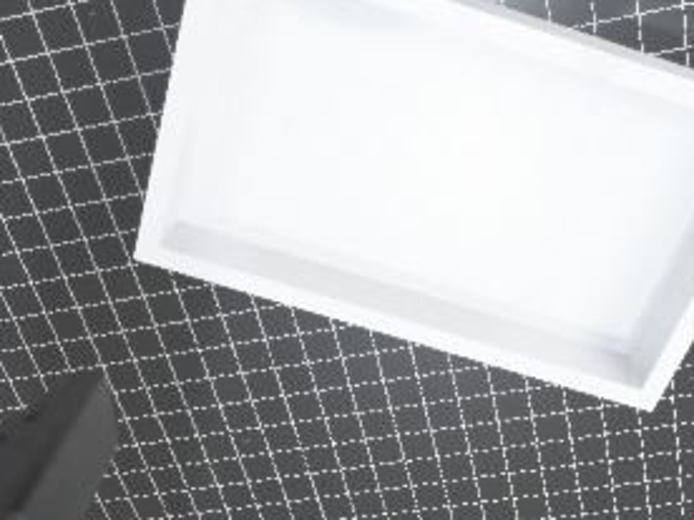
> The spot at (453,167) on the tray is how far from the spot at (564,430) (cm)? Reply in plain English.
Close to 11.6 centimetres.
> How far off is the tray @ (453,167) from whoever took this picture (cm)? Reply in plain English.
The tray @ (453,167) sits about 24.8 centimetres away.
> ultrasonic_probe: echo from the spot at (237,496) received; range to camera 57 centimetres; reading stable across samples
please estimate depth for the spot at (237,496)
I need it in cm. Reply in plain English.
Using the given value, 57 centimetres.
